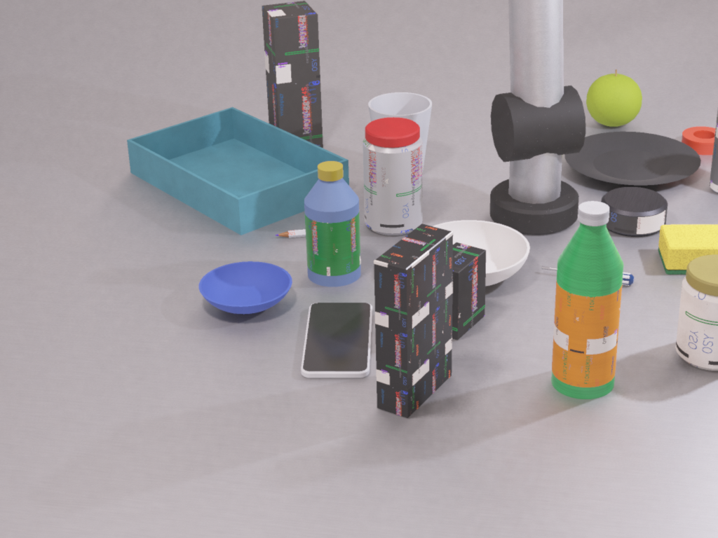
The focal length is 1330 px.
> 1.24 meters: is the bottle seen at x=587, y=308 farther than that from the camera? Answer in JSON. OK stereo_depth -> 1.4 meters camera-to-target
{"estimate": true}
